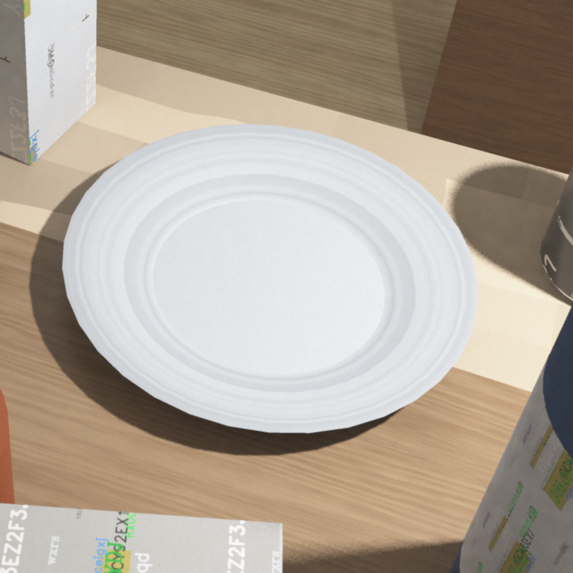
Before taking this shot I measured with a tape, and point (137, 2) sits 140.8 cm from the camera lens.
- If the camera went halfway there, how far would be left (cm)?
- 70.4 cm
